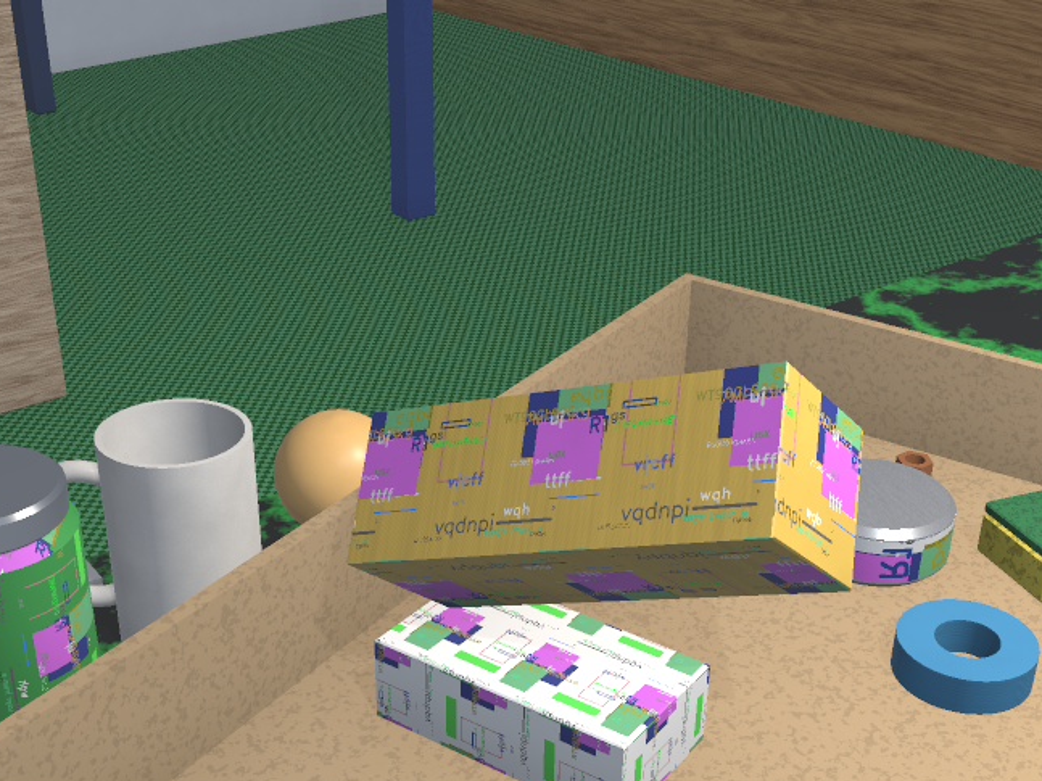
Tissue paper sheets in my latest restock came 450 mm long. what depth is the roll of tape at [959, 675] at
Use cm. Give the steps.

True size: about 6.6 cm
Endpoints: (894, 641), (1034, 672)
Size in the image = sqrt((1034 - 894)^2 + (672 - 641)^2) = 143 px
Focal length: about 1550 px
Distance from the camera = focal length * true size / size in the image = 1550 * 6.6 / 143 = 71.5 cm
